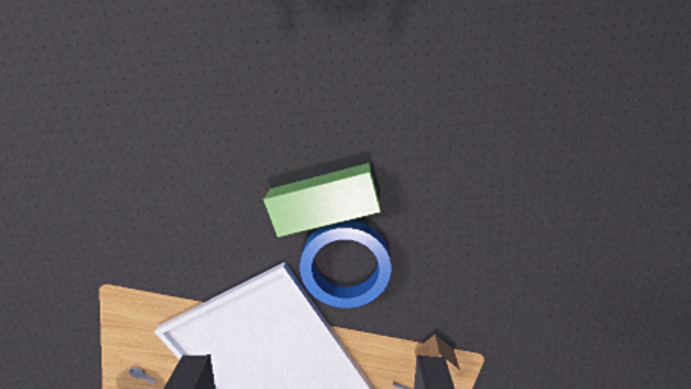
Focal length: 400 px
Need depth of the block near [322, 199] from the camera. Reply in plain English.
Seen from the camera, the block near [322, 199] lies at a depth of 16 inches.
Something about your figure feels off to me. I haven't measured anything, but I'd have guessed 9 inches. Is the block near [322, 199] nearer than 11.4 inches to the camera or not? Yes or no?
no
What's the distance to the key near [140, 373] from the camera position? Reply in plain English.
Seen from the camera, the key near [140, 373] lies at a depth of 21 inches.
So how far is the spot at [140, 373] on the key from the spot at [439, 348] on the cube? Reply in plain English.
A string stretched from the spot at [140, 373] on the key to the spot at [439, 348] on the cube would measure 15.6 inches.
